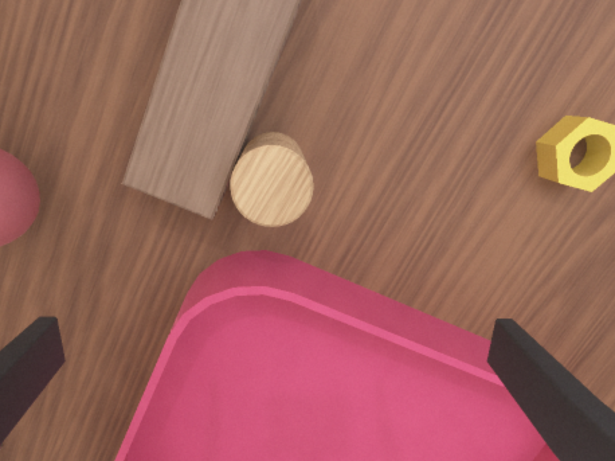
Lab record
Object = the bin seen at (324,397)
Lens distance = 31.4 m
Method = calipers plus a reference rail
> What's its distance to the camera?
It looks closer to 31.4cm, so I'd double-check that 31.4 m.
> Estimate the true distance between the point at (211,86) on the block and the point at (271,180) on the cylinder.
Around 5.3cm, point to point.
